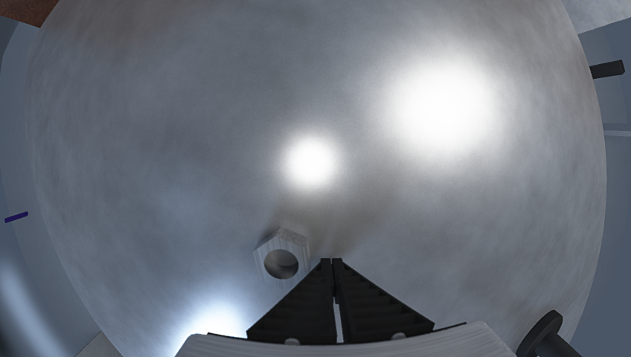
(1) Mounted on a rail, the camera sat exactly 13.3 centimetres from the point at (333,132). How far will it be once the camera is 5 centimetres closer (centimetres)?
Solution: Going by the figure you gave, it's 8.3 centimetres.
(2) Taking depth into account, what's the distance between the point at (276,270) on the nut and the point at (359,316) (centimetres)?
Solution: I get 7 centimetres.
